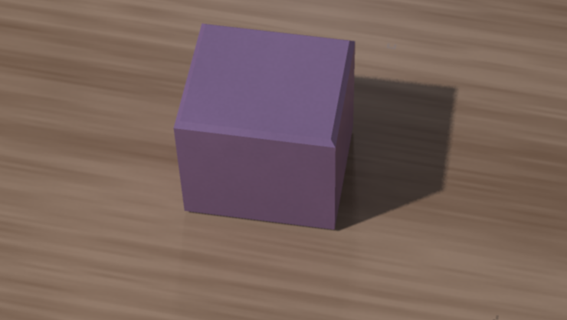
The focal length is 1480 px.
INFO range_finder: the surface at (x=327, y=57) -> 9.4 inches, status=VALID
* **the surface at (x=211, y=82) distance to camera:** 9.3 inches.
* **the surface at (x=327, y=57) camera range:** 9.4 inches.
